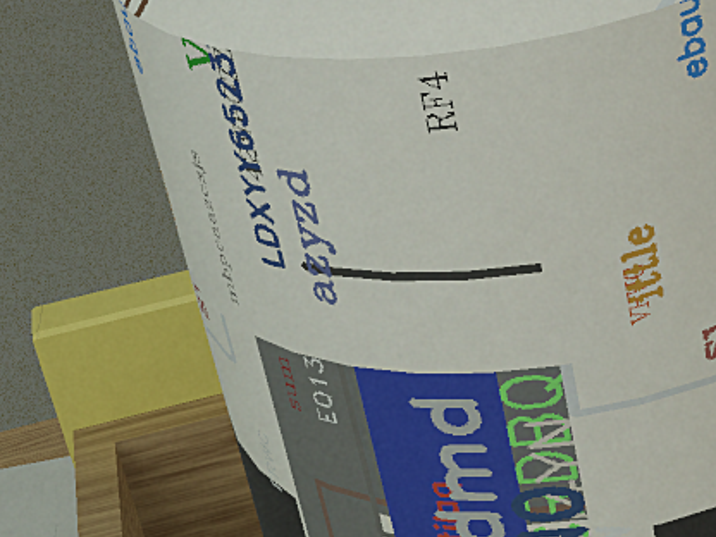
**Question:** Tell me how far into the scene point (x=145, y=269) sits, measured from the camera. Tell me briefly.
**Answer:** About 2687 mm.

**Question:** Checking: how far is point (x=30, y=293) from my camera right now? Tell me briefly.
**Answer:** 2693 mm from the camera.

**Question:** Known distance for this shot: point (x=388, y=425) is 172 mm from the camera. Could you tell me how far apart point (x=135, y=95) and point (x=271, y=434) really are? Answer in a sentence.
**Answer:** It comes to 2983 mm.

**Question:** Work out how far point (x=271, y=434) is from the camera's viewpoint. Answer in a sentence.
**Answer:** The depth is 184 mm.

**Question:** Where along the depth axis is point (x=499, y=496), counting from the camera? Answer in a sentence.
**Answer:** The depth is 172 mm.

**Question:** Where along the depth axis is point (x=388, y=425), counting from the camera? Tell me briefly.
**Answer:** 172 mm, as you mentioned.

